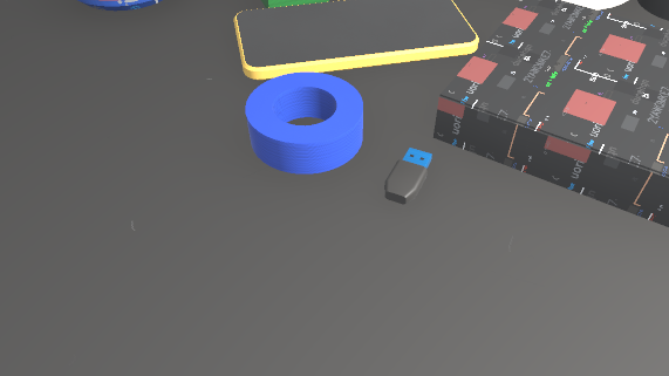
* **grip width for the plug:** 0.016 m.
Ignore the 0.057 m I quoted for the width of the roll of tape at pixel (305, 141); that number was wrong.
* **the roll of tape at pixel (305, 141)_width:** 0.055 m.
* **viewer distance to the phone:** 0.333 m.
